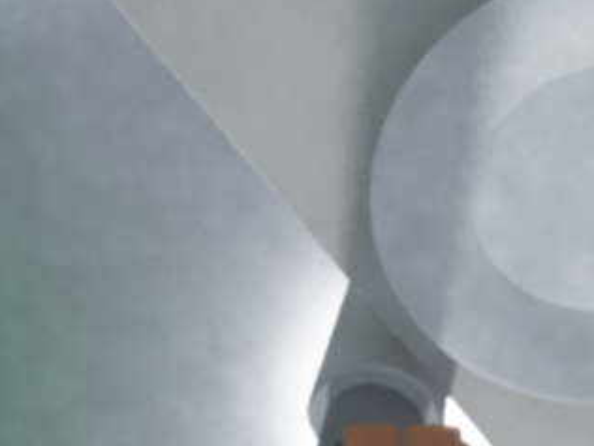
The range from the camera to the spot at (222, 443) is 55.6 inches.
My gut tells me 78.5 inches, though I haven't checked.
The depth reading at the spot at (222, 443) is 55.6 inches.
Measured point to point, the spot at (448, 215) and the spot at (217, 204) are 31.9 inches apart.
